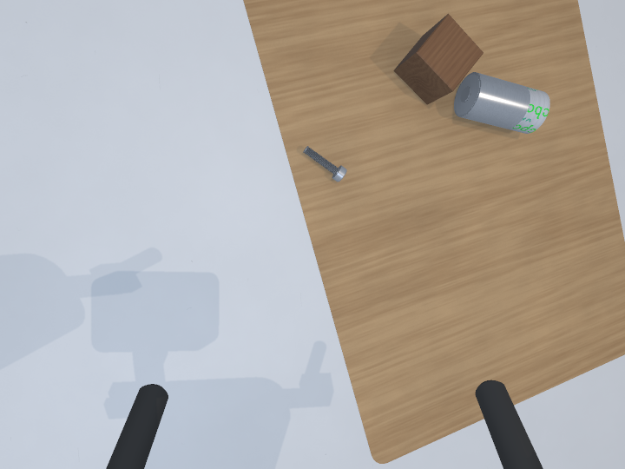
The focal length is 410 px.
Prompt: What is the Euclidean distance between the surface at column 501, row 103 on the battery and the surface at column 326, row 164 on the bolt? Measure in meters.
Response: approximately 0.135 meters

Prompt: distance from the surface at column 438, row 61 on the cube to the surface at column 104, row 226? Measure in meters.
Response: approximately 0.25 meters

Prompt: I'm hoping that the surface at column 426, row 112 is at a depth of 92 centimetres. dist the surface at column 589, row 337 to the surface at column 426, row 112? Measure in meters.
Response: approximately 0.251 meters

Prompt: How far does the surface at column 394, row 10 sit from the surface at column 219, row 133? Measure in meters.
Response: approximately 0.163 meters

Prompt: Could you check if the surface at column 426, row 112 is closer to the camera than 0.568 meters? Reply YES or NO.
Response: YES

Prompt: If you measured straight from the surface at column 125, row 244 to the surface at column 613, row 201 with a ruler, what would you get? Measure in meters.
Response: approximately 0.407 meters

